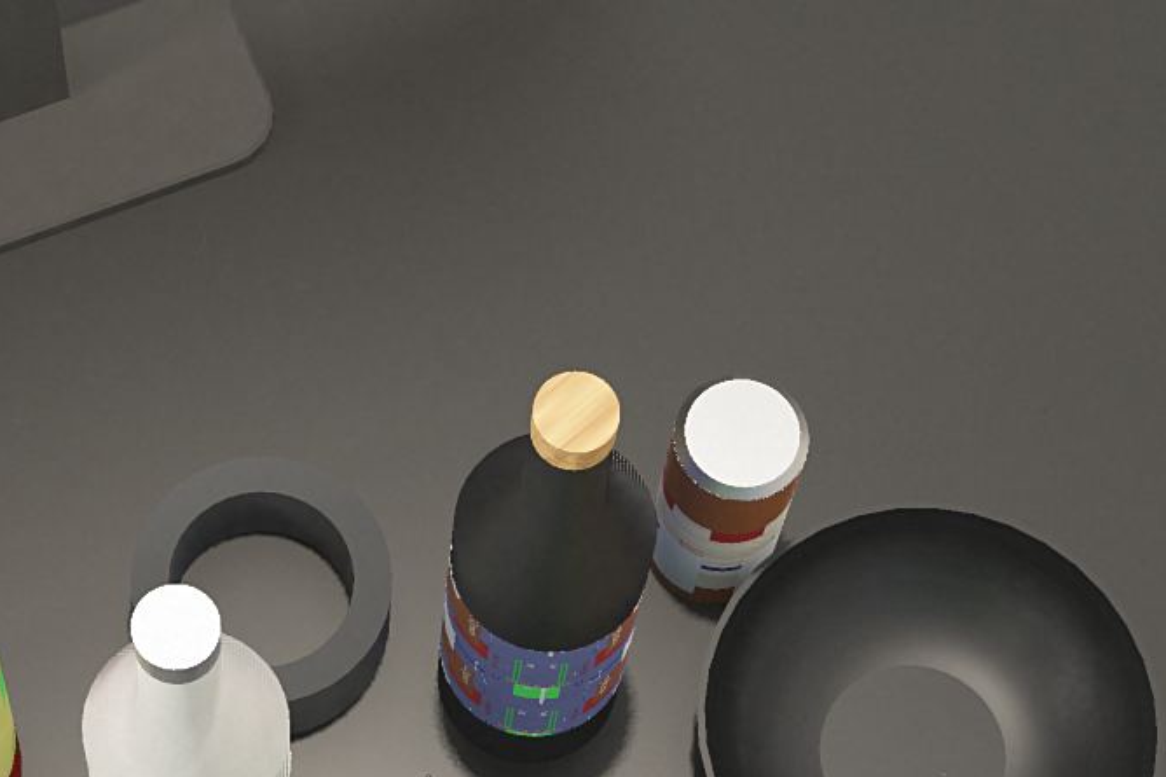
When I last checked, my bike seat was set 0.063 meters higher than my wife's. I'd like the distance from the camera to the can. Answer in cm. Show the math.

Physical size: about 5.1 cm
Edge pixels: (662, 472), (787, 504)
Apparent size = sqrt((787 - 662)^2 + (504 - 472)^2) = 129 px
Focal length: about 3780 px
Distance from the camera = focal length * physical size / apparent size = 3780 * 5.1 / 129 = 149.4 cm
